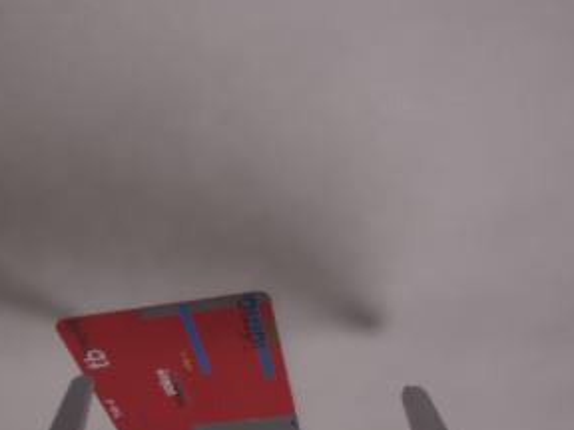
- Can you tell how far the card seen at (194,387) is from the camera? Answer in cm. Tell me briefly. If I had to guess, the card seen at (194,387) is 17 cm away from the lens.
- The camera is 14.4 cm from the card seen at (194,387).
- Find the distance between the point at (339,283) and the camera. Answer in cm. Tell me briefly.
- Roughly 12.5 cm.
